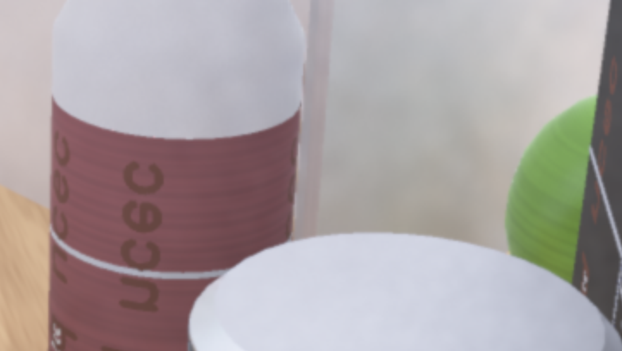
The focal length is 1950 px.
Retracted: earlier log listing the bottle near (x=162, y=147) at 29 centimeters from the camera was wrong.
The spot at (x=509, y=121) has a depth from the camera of 61 centimeters.
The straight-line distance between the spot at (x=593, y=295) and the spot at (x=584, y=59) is 24 centimeters.
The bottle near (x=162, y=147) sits 44 centimeters from the camera.
